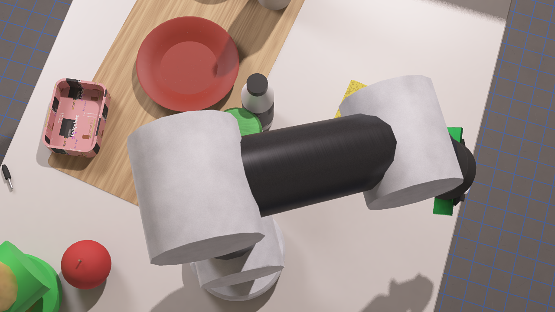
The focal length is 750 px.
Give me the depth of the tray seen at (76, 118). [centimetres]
117.6
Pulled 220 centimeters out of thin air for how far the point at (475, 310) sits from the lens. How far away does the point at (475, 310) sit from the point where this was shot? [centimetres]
202.2
